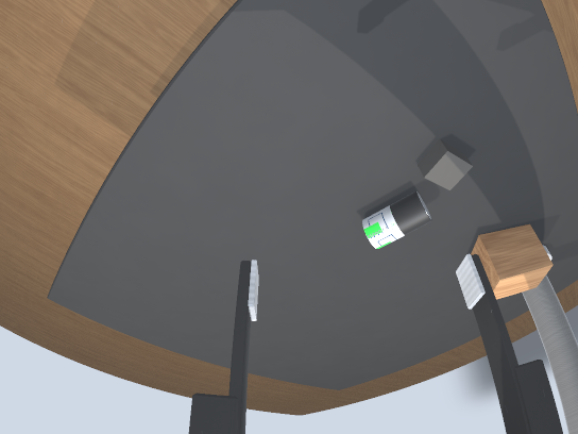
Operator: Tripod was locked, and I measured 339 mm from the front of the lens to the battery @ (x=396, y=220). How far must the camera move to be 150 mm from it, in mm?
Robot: 189 mm
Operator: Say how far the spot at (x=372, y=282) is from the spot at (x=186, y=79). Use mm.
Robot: Approx. 383 mm
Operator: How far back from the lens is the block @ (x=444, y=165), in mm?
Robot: Approx. 299 mm
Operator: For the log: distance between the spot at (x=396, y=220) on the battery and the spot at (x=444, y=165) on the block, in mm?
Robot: Approx. 78 mm
